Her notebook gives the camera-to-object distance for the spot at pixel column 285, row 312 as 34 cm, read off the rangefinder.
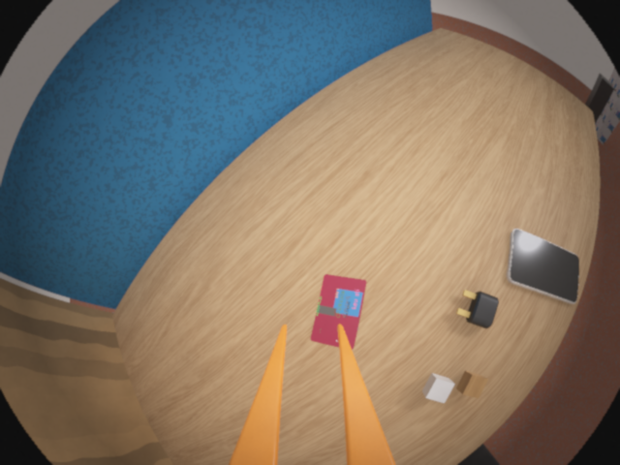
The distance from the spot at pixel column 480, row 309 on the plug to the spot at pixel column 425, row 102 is 47 cm.
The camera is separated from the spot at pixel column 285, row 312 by 34 cm.
